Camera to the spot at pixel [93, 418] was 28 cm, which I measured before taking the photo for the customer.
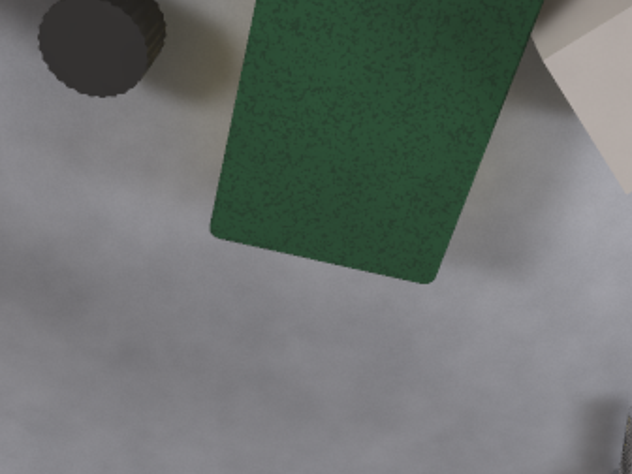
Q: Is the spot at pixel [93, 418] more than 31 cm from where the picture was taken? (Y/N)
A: N.
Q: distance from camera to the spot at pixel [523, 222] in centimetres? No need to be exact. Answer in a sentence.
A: That's 22 cm.
